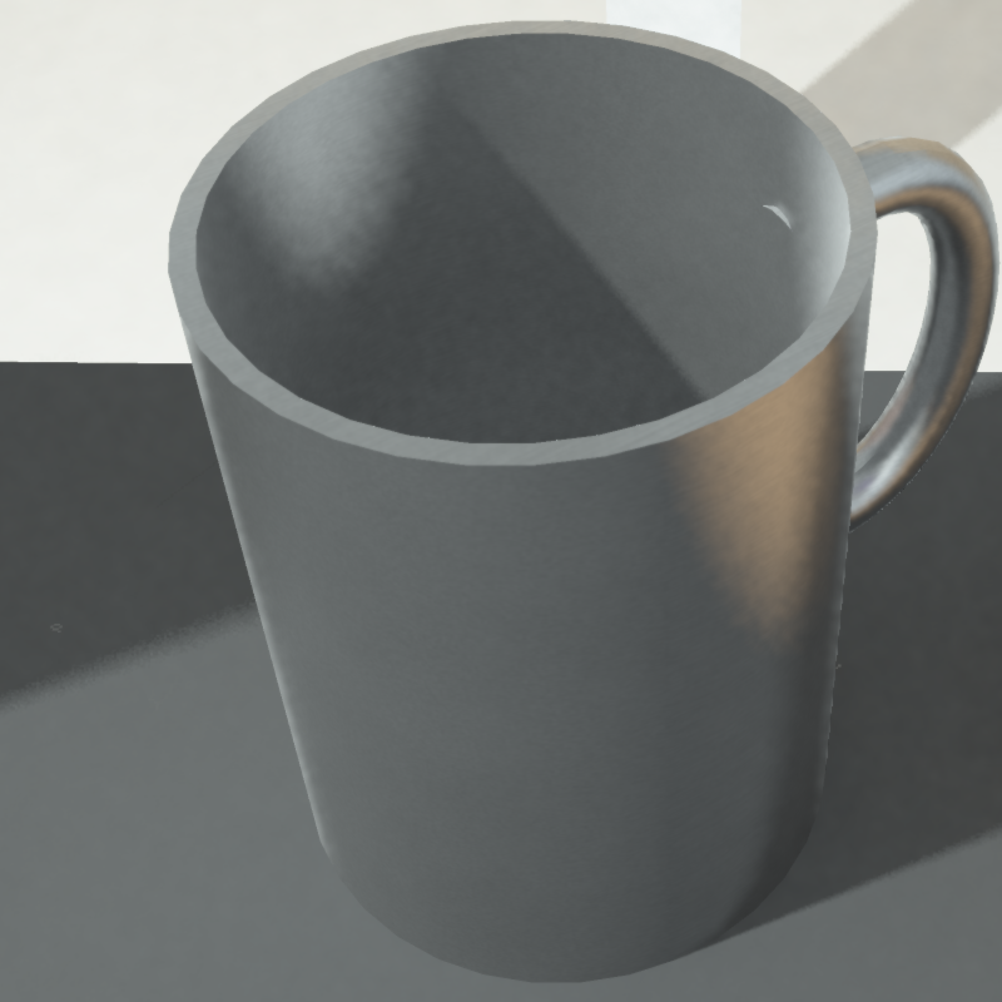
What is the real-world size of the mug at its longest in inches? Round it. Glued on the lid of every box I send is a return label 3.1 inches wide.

5 inches

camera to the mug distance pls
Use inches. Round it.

8 inches

